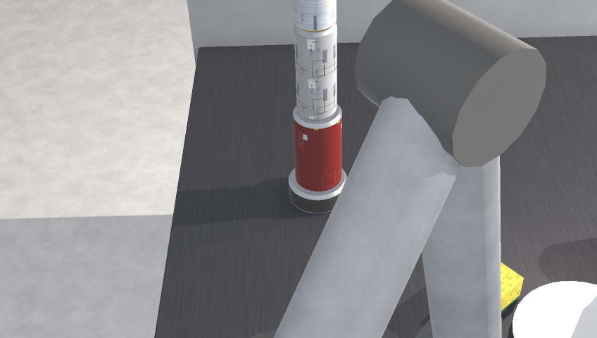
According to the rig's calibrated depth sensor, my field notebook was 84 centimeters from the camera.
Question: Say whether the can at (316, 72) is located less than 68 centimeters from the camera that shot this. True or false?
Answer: false

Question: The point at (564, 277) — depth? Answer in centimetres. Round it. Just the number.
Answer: 106

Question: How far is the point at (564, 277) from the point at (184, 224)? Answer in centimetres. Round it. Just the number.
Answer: 52

